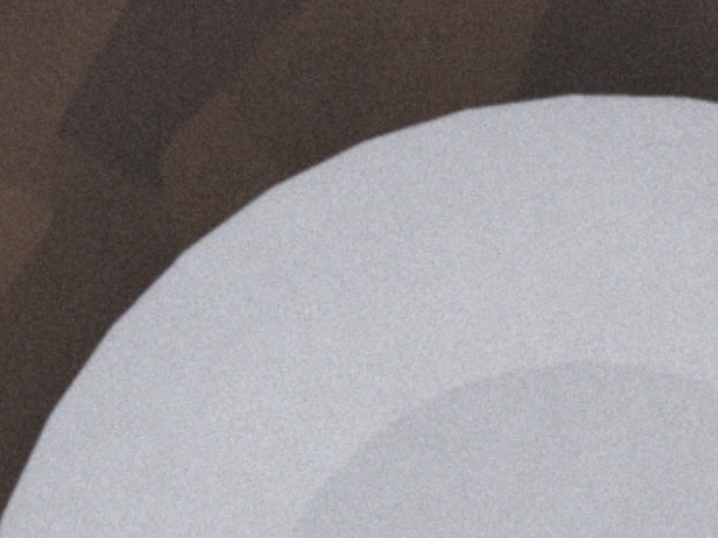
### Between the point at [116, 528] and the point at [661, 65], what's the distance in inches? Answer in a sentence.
The straight-line distance between the point at [116, 528] and the point at [661, 65] is 6.6 inches.

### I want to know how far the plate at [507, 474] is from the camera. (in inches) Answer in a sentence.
The distance between the lens and the plate at [507, 474] is 8 inches.

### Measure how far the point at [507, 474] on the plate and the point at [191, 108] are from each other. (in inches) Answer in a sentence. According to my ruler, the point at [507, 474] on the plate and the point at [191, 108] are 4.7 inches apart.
Going straight from the point at [507, 474] on the plate to the point at [191, 108] covers 4.7 inches.

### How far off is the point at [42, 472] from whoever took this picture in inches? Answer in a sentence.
The distance from the camera to the point at [42, 472] is 7.6 inches.

